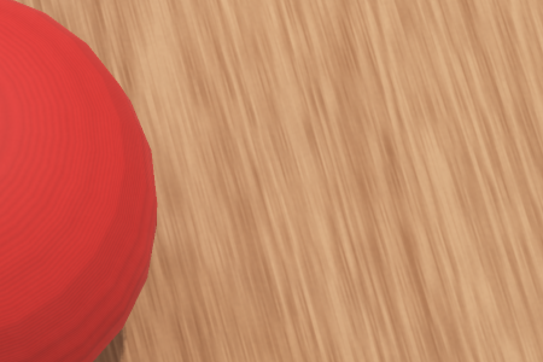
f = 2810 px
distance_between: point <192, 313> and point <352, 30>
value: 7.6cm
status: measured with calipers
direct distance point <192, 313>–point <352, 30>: 7.6cm.
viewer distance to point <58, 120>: 52.5cm.
